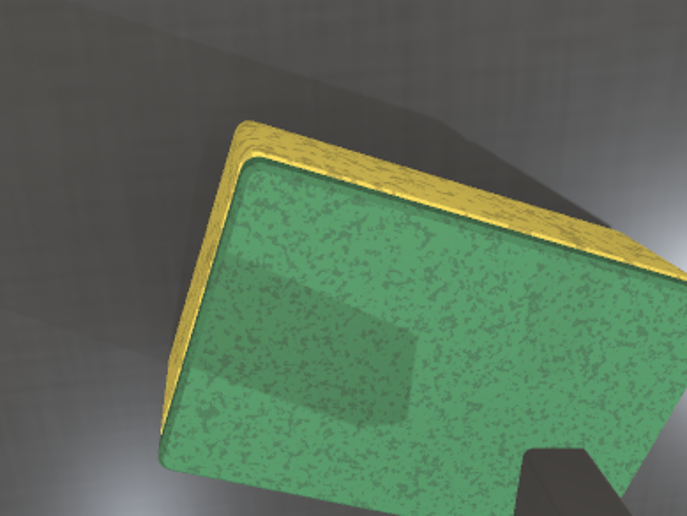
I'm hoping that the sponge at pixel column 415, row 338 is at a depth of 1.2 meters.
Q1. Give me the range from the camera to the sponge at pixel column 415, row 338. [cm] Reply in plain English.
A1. The range from the camera to the sponge at pixel column 415, row 338 is 11.6 centimeters.

